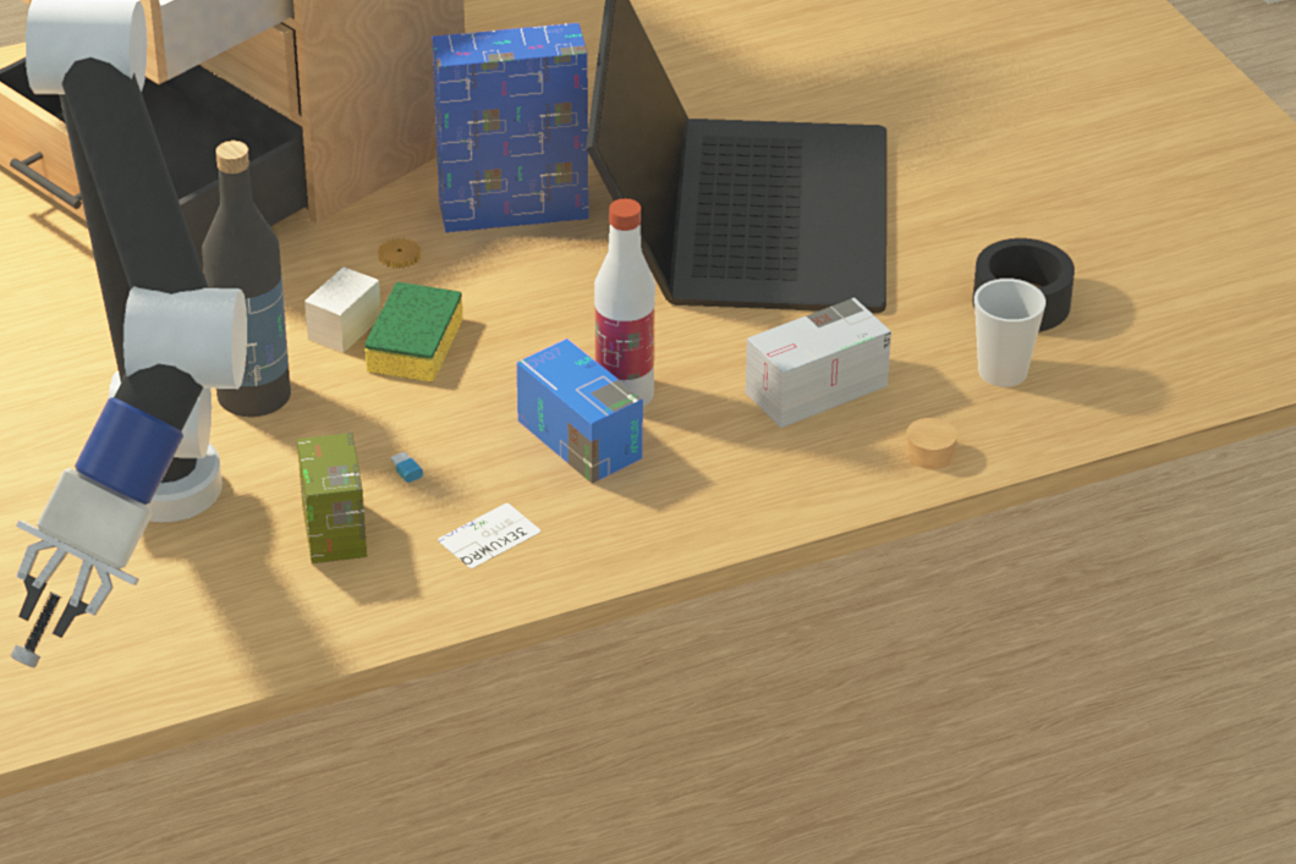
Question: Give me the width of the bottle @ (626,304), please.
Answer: 0.06 metres

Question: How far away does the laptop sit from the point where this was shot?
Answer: 3.54 metres

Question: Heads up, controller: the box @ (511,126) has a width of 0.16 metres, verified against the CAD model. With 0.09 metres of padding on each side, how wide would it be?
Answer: 0.34 metres

